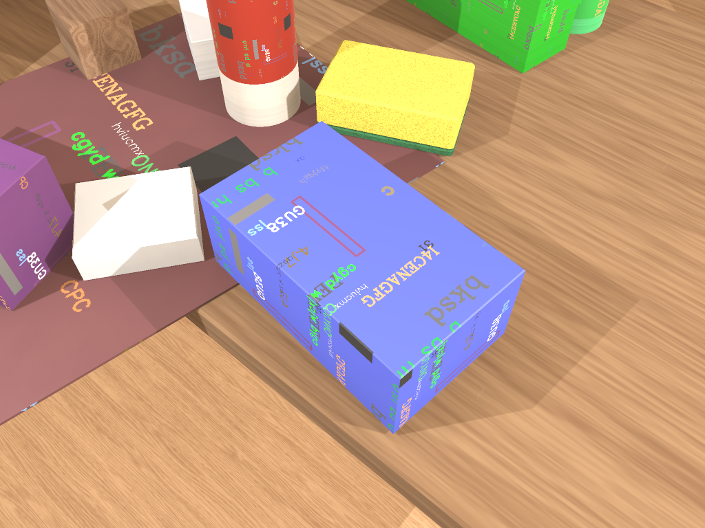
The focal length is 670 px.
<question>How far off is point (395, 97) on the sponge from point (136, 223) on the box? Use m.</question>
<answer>0.202m</answer>
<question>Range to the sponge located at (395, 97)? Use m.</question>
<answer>0.487m</answer>
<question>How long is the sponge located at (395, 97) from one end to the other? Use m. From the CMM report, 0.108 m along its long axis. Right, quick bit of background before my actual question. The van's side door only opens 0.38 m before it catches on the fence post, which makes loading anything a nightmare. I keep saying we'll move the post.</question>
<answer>0.108m</answer>
